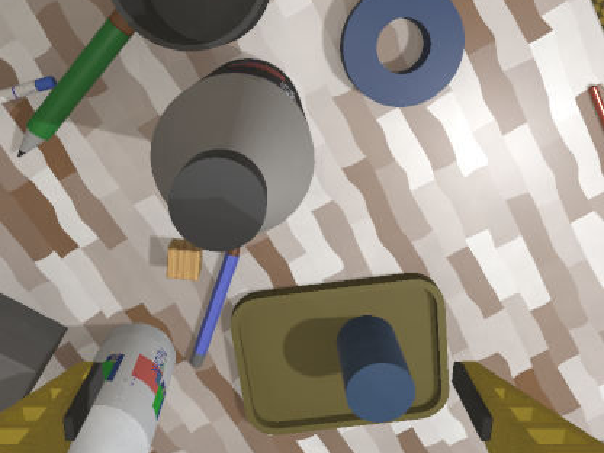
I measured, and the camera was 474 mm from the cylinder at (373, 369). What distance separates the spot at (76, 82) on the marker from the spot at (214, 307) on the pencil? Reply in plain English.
Straight line: 231 mm.
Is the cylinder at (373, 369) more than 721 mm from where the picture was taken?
no
